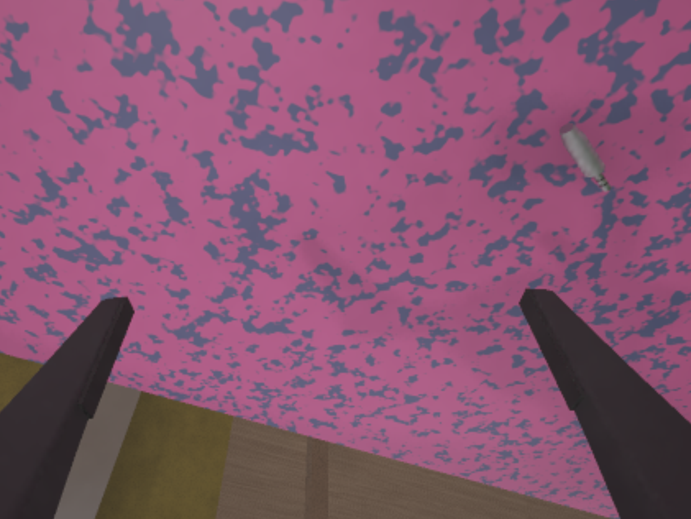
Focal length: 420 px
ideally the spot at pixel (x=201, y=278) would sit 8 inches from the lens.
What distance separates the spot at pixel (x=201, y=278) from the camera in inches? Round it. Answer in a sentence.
The camera sees the spot at pixel (x=201, y=278) at a depth of 9 inches.

